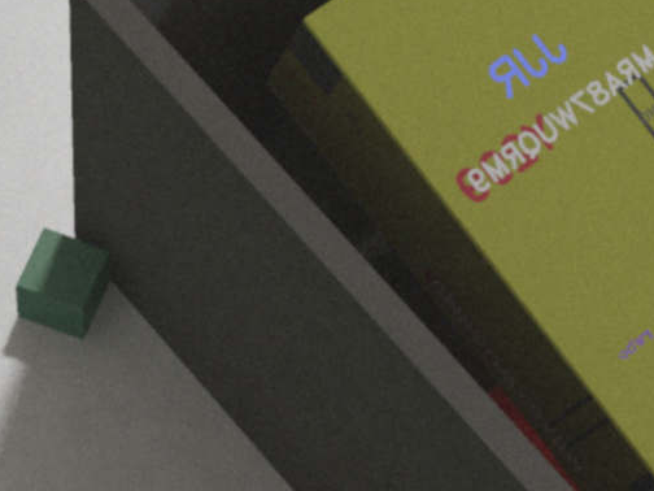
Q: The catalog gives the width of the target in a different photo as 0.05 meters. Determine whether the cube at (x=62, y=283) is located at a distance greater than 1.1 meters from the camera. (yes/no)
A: no
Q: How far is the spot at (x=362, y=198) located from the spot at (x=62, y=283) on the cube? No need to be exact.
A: Somewhere around 0.12 meters.
